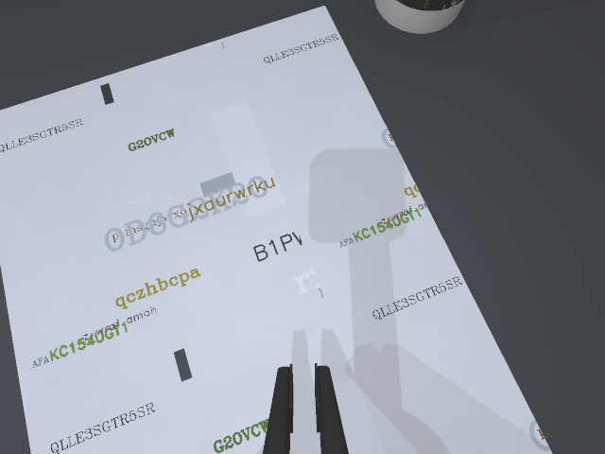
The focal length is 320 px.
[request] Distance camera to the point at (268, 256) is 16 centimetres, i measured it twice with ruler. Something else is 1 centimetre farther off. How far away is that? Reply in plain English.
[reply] It works out to 17 centimetres.
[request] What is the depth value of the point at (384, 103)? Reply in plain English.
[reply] The point at (384, 103) has a depth from the camera of 18.1 centimetres.
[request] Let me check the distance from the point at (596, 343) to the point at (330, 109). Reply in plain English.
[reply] The distance from the point at (596, 343) to the point at (330, 109) is 17.5 centimetres.
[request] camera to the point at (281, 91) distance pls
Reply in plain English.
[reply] The point at (281, 91) is at a depth of 18.3 centimetres.
